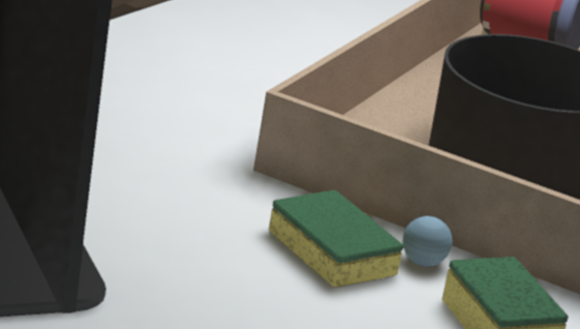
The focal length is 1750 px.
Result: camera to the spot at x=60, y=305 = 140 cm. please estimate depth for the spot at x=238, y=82 219 cm.
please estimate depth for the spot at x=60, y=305 140 cm.
